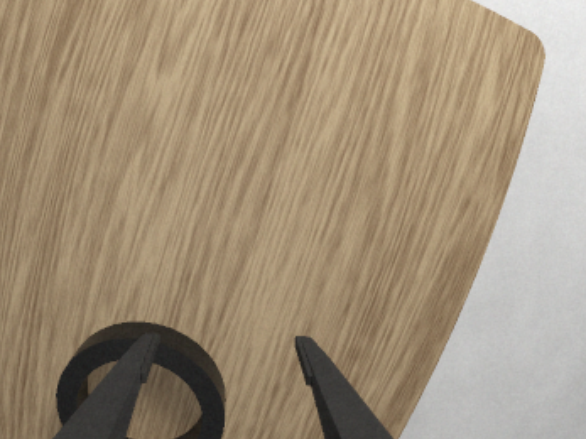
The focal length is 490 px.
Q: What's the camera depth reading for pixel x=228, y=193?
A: 265 millimeters
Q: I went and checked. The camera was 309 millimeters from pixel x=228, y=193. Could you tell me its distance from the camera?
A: 309 millimeters
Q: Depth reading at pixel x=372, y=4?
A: 296 millimeters
